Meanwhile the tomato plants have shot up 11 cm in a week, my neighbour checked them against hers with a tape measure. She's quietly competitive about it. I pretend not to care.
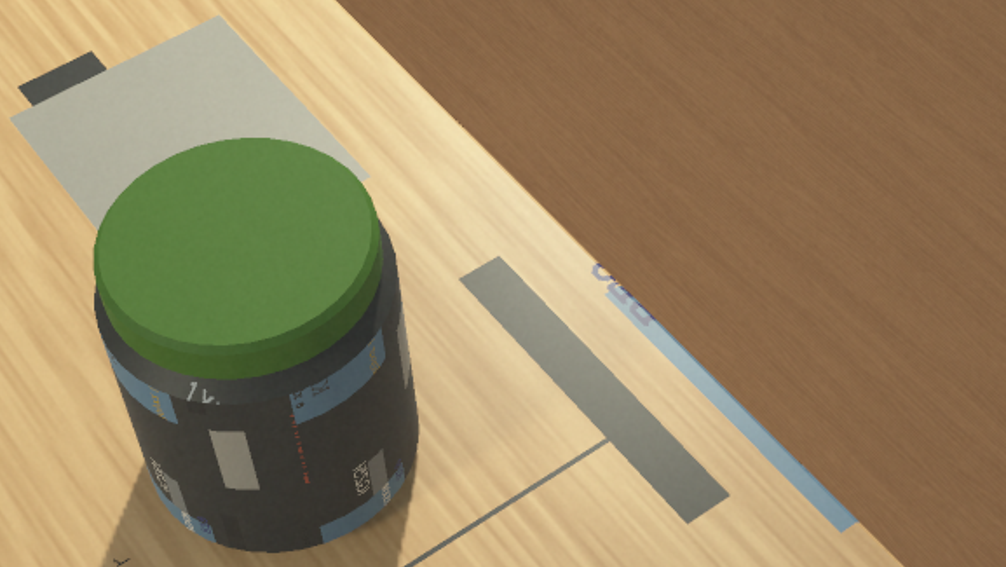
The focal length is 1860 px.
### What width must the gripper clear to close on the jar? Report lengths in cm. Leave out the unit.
8.5

